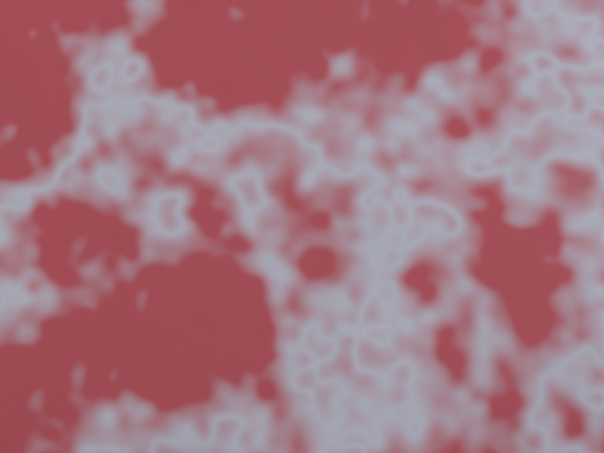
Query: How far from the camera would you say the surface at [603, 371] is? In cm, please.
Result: Maybe 11.6 cm.
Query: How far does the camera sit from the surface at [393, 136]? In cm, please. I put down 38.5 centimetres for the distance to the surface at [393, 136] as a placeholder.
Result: I'd estimate 11.6 cm.
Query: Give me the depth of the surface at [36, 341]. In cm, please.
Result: That's 11.3 cm.
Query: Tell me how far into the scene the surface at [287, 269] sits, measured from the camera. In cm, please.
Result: 11.5 cm, roughly.
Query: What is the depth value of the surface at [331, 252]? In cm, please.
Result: Somewhere near 11.5 cm.
